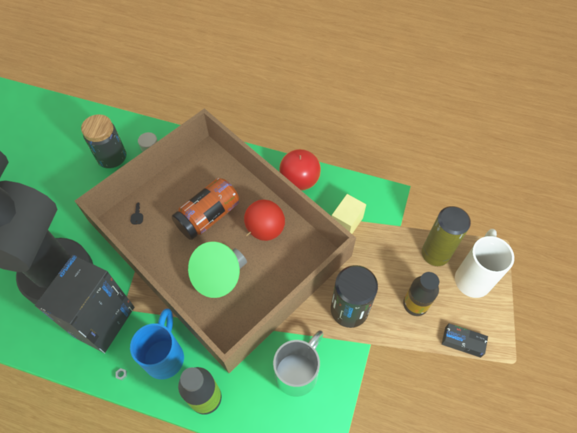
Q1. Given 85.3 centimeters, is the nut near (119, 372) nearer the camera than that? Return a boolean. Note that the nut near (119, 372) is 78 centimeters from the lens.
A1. True

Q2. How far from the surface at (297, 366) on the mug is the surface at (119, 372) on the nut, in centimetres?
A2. 26 centimeters

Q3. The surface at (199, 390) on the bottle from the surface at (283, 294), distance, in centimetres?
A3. It comes to 22 centimeters.

